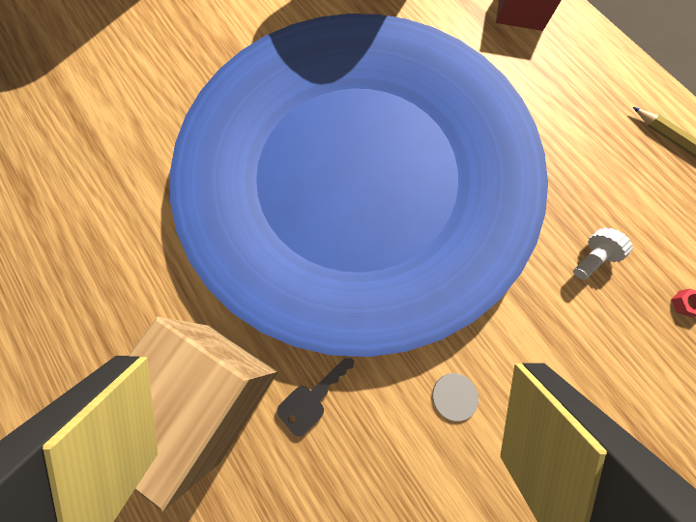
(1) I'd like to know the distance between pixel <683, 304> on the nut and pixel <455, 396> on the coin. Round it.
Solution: About 13 cm.
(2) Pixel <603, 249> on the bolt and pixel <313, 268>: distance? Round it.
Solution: About 16 cm.
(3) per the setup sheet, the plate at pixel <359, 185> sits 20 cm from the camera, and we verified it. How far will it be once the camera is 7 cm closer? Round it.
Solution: 13 cm.
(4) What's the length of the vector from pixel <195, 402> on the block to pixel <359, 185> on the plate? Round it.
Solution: About 13 cm.
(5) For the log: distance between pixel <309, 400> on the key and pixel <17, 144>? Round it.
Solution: About 23 cm.
